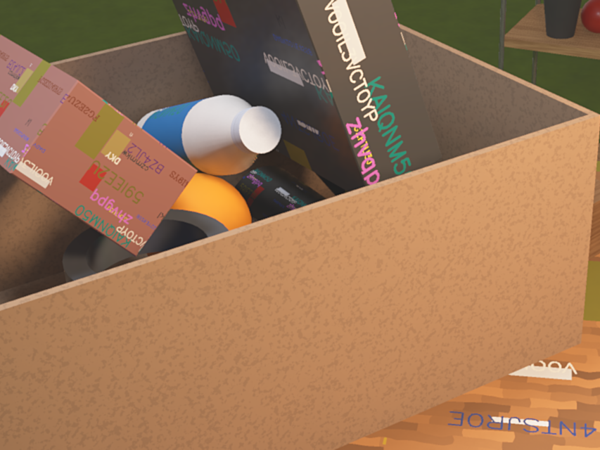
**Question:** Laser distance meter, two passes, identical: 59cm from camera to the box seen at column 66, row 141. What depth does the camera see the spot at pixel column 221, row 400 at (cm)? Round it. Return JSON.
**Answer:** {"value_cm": 59}

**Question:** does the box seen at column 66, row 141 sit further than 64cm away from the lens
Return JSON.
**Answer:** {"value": false}

